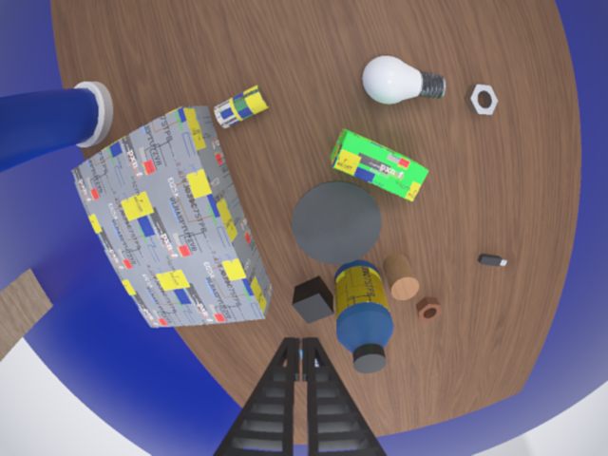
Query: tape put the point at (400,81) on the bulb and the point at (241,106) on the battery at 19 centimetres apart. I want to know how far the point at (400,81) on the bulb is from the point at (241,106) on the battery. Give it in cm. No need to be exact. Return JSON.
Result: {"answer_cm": 19}
